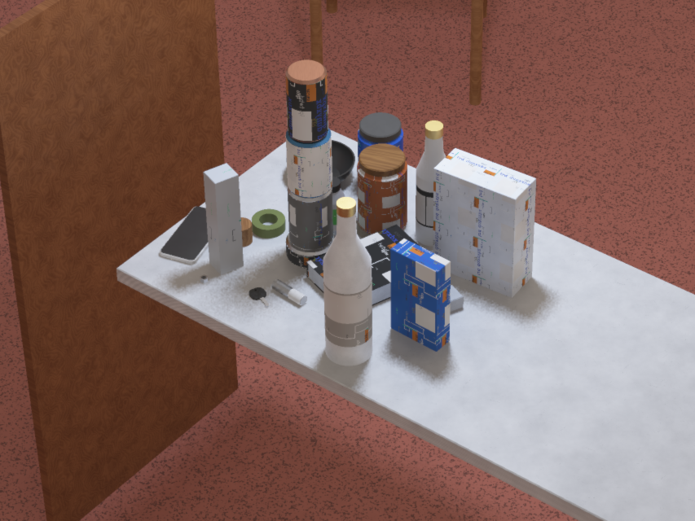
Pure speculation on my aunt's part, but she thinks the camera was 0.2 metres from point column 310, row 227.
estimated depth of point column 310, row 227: 3.9 metres
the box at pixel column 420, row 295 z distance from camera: 3.8 metres
